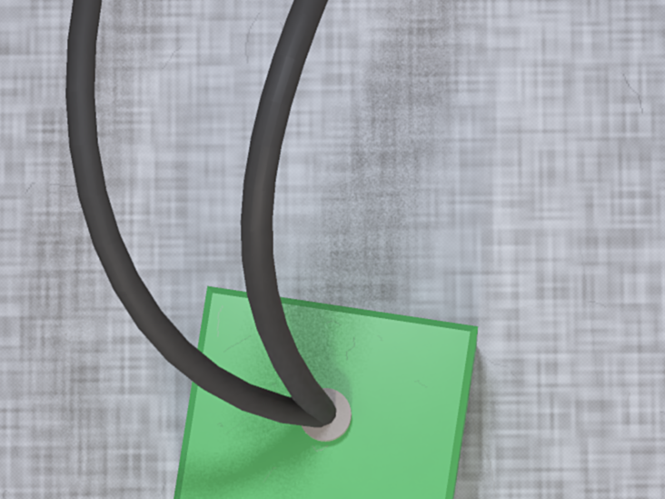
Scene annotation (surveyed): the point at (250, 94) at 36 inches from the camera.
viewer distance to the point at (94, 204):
30 inches.
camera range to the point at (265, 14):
36 inches.
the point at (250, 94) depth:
36 inches.
